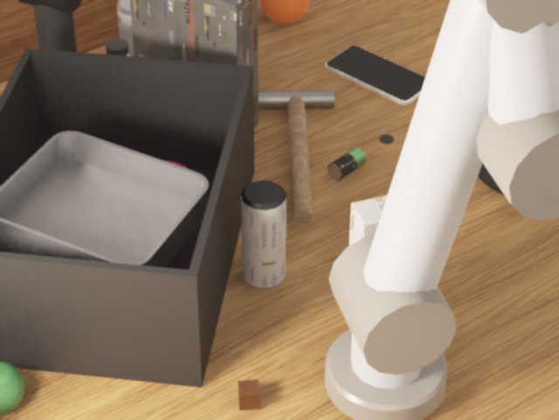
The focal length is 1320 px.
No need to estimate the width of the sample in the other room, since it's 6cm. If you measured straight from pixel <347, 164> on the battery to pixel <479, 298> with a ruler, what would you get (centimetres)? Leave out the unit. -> 28.2
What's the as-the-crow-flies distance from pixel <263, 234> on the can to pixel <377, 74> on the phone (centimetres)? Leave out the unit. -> 49.5
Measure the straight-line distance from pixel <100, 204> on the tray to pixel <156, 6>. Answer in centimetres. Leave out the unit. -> 32.3
